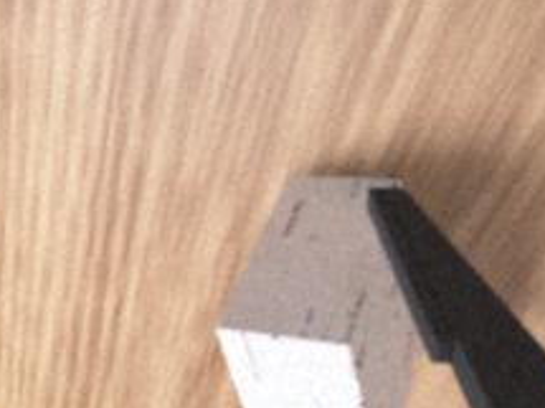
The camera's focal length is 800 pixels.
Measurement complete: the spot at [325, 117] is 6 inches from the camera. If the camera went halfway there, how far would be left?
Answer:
3 inches
